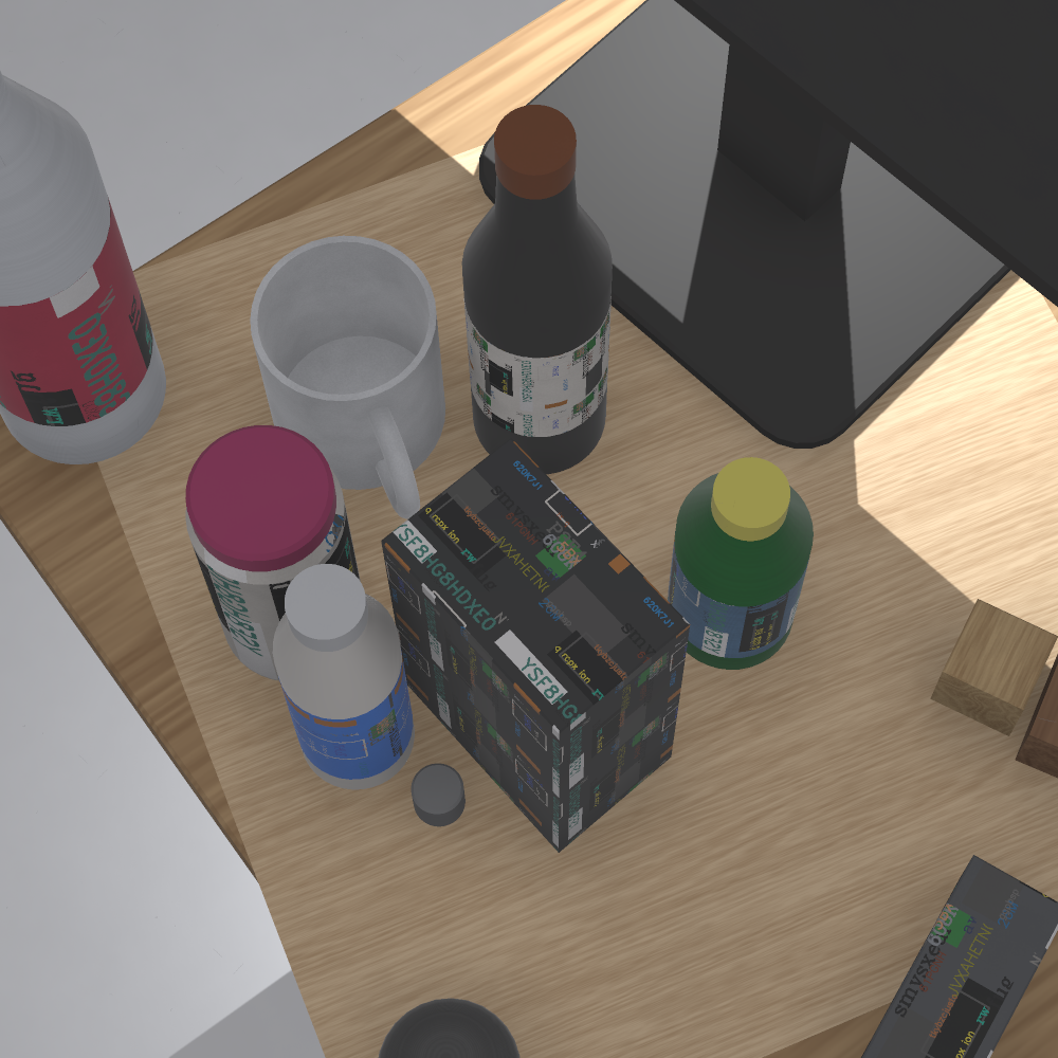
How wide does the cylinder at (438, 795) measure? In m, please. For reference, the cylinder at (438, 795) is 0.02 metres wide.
0.02 metres.
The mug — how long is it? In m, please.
0.11 metres.
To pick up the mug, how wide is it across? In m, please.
0.07 metres.
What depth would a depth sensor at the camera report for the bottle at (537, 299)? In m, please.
0.9 metres.
